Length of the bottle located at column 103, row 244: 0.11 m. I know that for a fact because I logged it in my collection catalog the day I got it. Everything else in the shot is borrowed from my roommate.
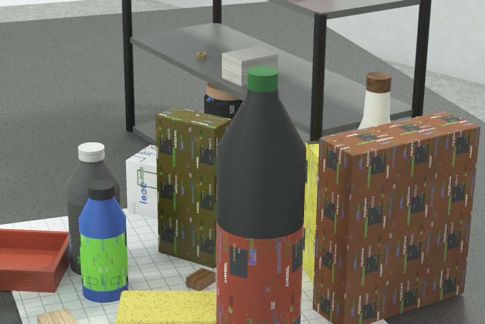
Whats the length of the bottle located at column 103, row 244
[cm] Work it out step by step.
Physical size = 11.0 cm (your figure)
No estimate is needed, so the answer is 11.0 cm.
